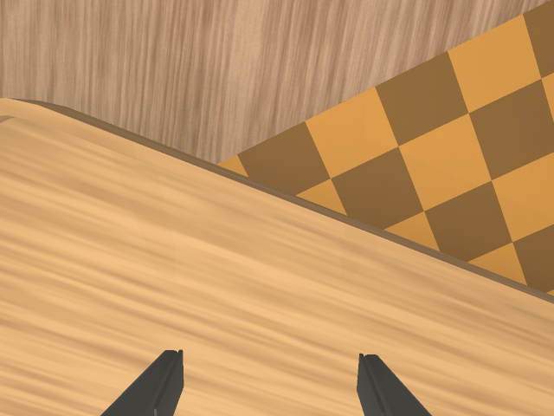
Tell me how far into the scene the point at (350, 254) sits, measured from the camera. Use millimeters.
Approx. 137 mm.

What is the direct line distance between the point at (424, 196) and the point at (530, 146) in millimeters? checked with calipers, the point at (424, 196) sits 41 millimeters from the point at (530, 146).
41 mm.

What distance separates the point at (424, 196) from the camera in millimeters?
Approx. 136 mm.

